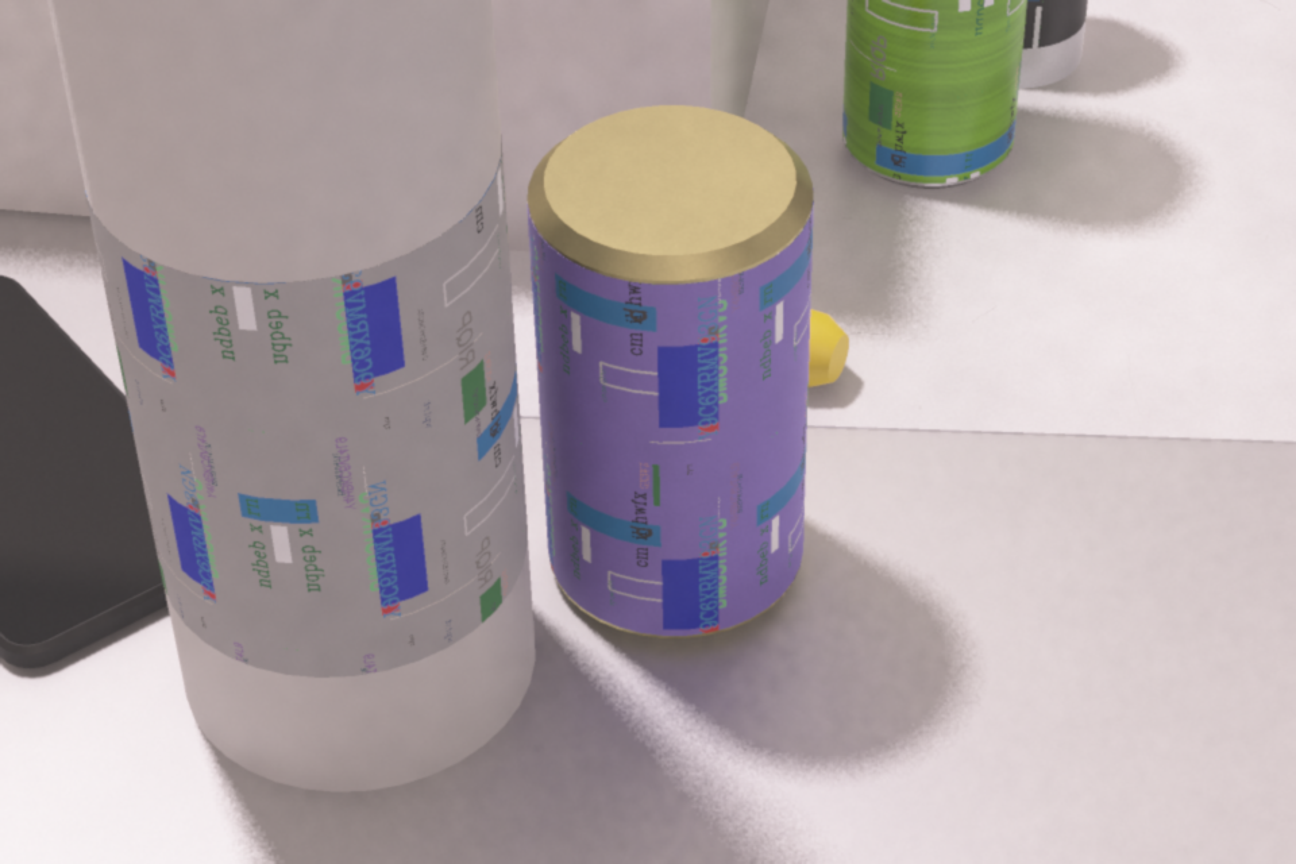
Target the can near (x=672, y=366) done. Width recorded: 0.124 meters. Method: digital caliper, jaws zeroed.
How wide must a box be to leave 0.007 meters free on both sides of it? Going by the figure you gave, it's 0.138 meters.
